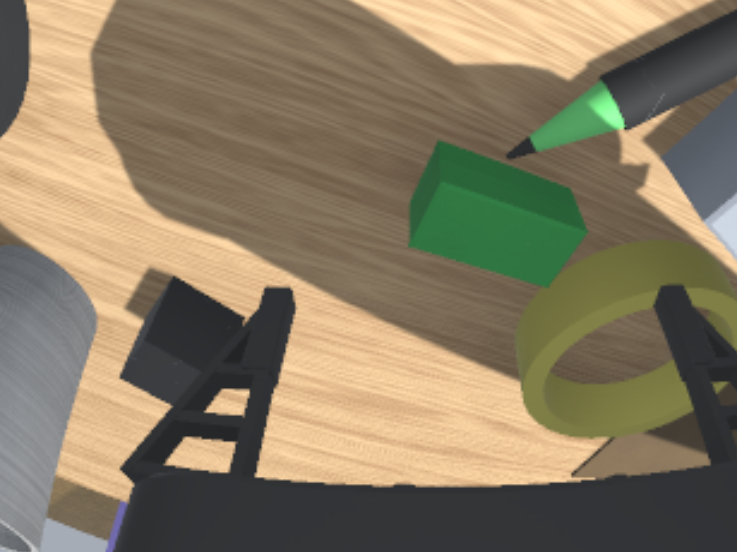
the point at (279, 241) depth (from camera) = 17.6 centimeters
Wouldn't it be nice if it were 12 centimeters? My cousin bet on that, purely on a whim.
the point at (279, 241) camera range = 17.6 centimeters
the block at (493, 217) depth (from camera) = 13.4 centimeters
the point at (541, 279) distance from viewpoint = 14.7 centimeters
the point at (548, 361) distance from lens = 17.2 centimeters
